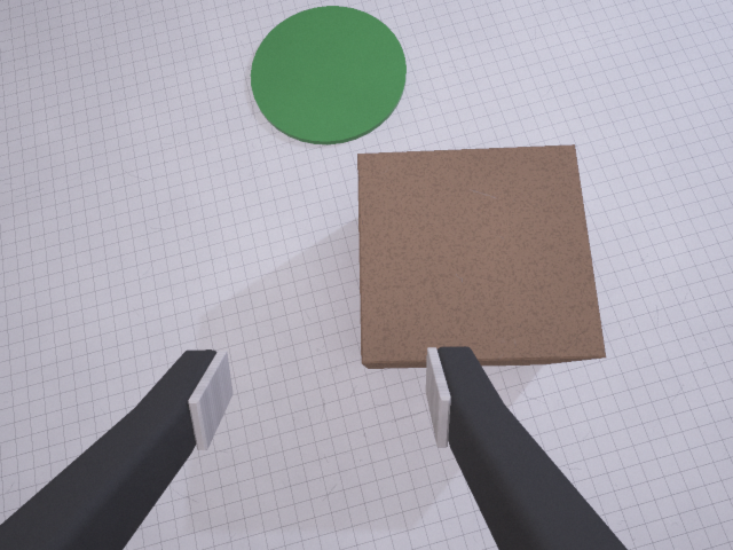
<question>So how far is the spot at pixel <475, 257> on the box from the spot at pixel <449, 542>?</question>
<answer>Roughly 14.6 centimetres</answer>
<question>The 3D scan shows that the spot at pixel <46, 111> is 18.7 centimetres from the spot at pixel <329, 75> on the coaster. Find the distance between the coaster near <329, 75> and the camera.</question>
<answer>Roughly 28.4 centimetres</answer>
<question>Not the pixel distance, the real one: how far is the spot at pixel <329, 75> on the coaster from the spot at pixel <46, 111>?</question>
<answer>18.7 centimetres</answer>
